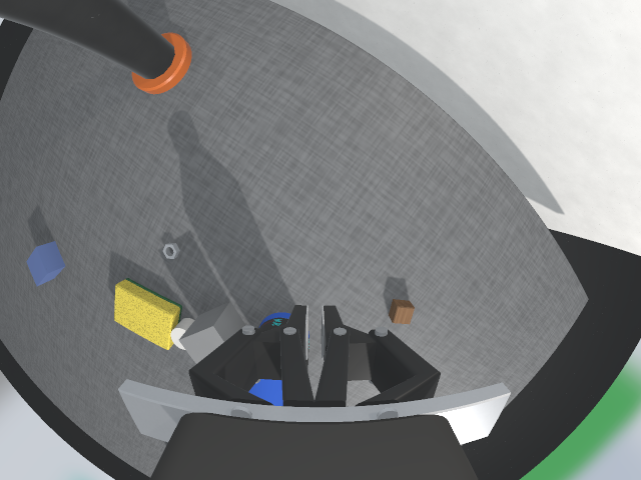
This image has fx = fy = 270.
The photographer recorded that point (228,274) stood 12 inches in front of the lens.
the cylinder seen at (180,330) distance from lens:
11 inches.
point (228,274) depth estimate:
12 inches.
